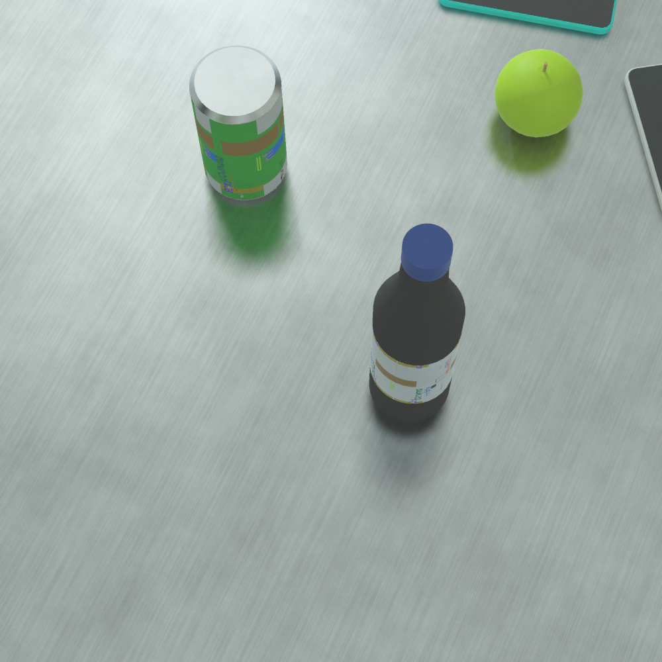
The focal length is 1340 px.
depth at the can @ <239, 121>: 94.9 cm.
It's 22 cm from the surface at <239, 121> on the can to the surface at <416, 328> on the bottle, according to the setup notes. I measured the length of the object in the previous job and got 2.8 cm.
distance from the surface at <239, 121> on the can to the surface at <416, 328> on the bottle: 22 cm.
